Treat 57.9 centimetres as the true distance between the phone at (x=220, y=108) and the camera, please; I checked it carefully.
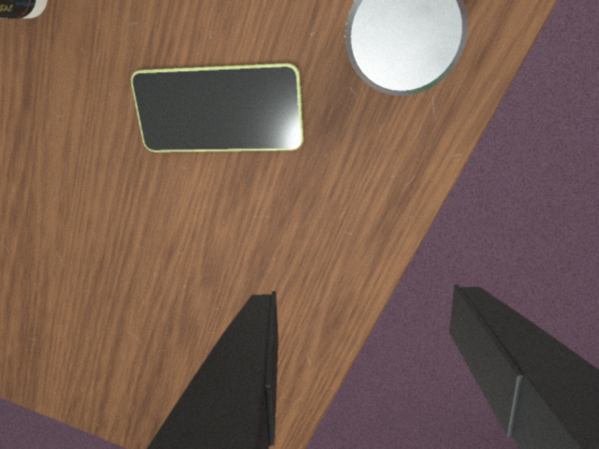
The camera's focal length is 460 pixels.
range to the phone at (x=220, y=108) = 57.9 centimetres.
